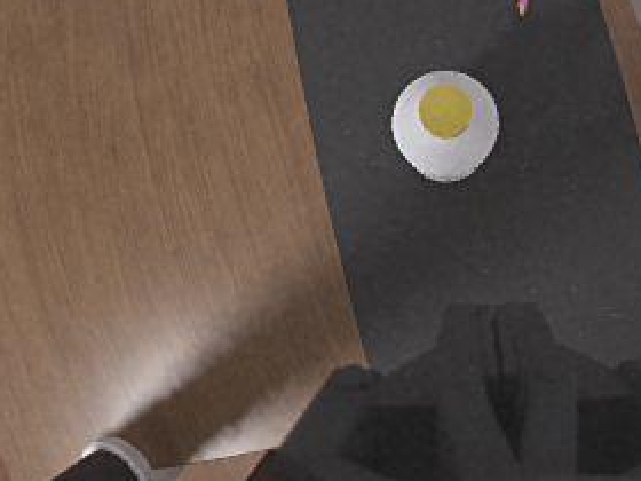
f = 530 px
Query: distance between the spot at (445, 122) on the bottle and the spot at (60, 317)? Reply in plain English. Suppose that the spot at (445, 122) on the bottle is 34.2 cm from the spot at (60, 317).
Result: The straight-line distance between the spot at (445, 122) on the bottle and the spot at (60, 317) is 34.2 cm.
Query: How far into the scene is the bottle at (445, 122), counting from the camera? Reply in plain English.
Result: The scene depth at the bottle at (445, 122) is 20.5 cm.
